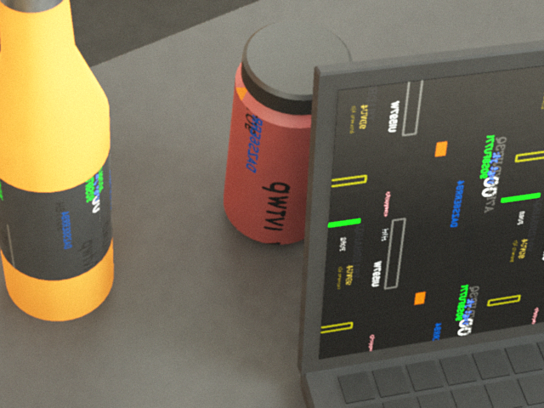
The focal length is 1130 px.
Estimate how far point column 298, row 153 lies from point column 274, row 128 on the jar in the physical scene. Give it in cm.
2.2
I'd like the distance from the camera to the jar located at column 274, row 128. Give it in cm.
57.8
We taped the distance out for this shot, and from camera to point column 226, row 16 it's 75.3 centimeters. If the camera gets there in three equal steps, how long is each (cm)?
25.1
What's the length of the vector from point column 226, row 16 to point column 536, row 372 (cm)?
31.3
